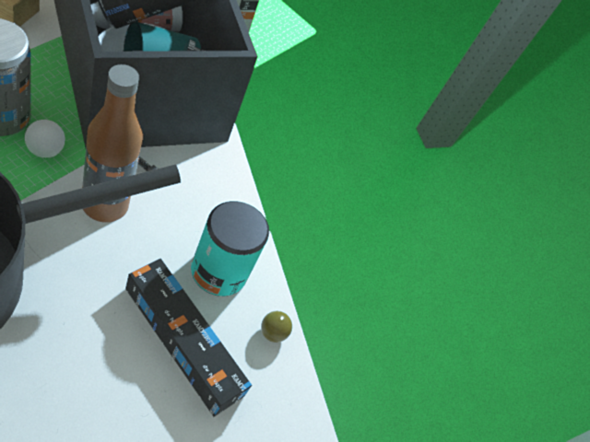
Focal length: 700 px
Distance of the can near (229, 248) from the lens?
about 30.9 in
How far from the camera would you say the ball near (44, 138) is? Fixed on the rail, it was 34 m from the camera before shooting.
That 34 m doesn't fit this picture. I'd estimate 34.2 in.
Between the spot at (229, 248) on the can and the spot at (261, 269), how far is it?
about 5.3 in
